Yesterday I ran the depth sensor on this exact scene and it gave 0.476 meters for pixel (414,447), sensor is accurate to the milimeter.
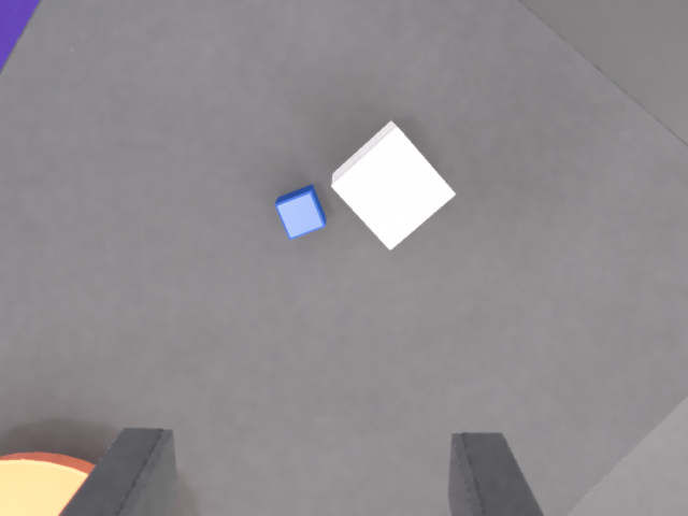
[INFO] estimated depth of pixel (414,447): 0.476 meters
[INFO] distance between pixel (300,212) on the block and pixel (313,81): 0.084 meters
